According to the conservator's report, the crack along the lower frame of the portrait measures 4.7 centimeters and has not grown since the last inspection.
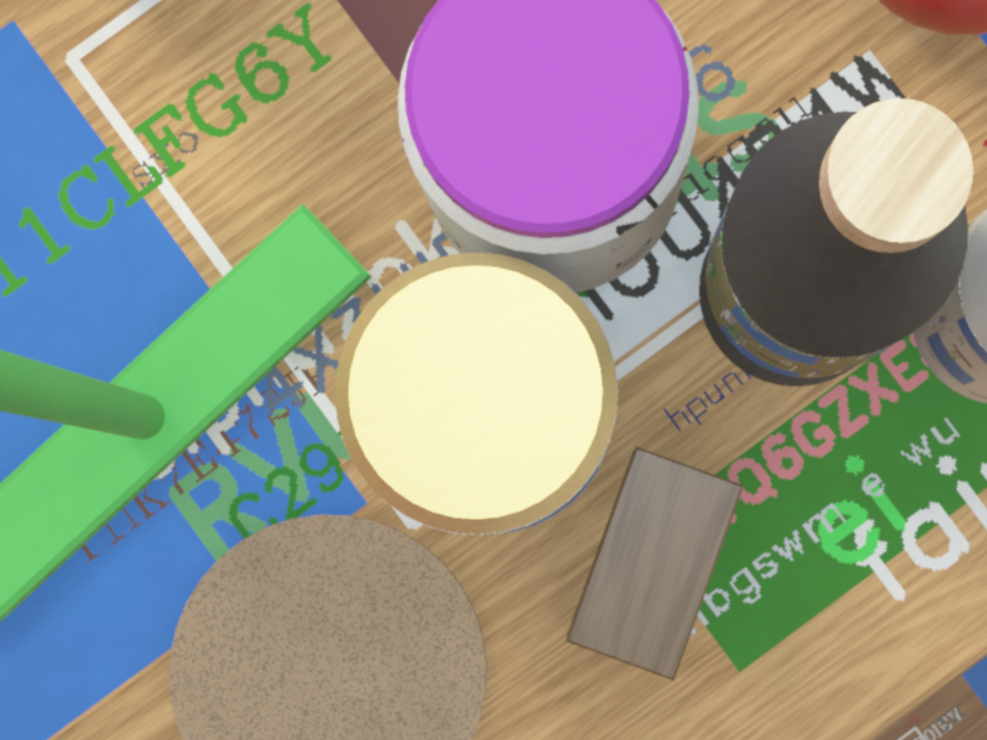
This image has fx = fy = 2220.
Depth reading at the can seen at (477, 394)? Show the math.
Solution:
Real size ≈ 7.3 cm
Endpoints: (336, 393), (616, 393)
Apparent size = 616 - 336 = 280 px
Distance = focal length · real size / apparent size = 2220 · 7.3 / 280 = 57.9 cm
